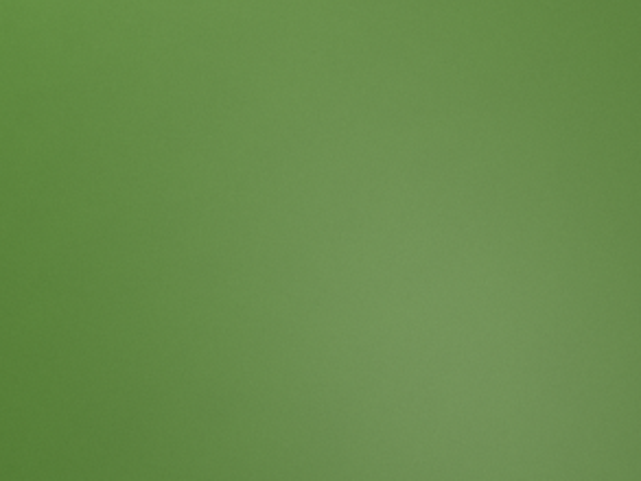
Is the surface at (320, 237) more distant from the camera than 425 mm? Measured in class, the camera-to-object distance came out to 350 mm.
No.

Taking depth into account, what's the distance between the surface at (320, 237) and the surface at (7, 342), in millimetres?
Approx. 144 mm.

